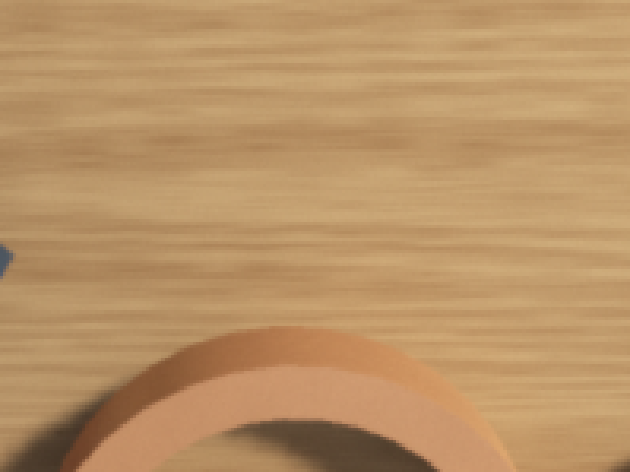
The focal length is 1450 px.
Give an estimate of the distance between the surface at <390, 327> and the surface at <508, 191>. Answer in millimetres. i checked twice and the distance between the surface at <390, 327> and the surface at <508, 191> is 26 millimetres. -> 26
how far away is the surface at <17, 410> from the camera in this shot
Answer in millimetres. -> 212
